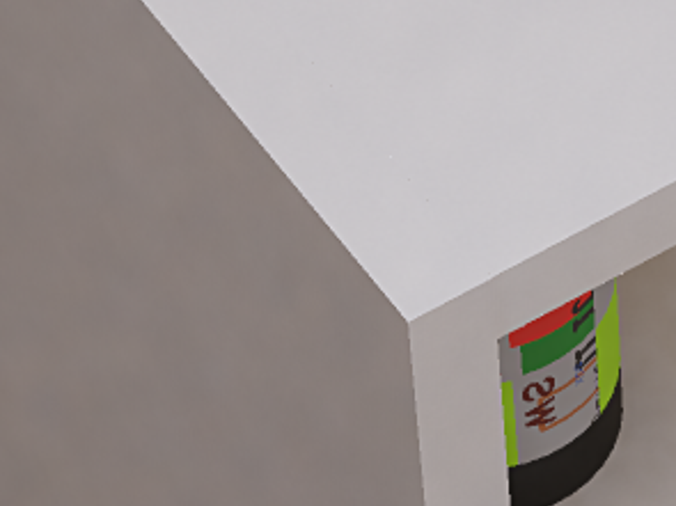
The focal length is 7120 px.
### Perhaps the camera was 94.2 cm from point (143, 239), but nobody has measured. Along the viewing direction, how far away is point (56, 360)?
The depth is 124.6 cm.

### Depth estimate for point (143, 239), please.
Approximately 116.3 cm.

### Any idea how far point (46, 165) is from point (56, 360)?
6.2 cm or so.

